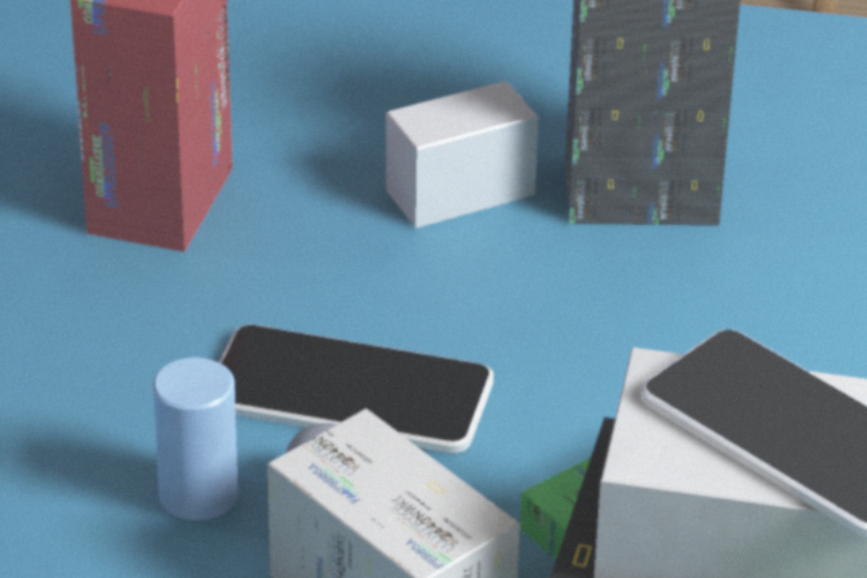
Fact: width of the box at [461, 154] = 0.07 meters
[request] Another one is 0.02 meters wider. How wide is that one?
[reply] 0.09 meters
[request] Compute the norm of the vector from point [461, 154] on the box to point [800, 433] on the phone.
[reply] 0.31 meters
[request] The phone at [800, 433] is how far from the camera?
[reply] 1.07 meters
